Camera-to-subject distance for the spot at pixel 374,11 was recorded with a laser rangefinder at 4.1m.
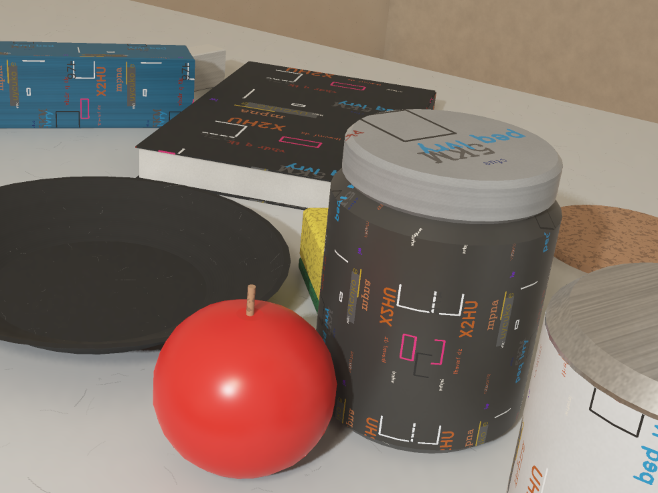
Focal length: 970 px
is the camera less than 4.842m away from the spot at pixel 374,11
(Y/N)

Y

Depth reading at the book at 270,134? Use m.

0.581m

